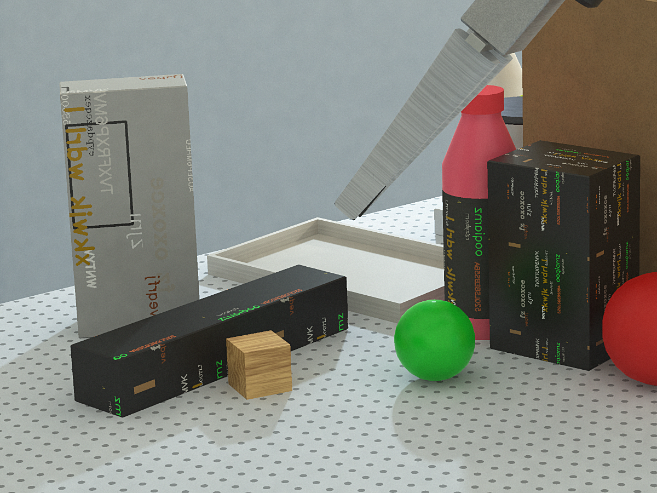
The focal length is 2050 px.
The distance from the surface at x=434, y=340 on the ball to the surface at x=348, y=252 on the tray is 1 foot.
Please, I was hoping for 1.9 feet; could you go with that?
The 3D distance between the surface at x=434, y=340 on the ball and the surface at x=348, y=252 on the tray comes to 1 foot.
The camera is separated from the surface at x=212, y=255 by 5 feet.
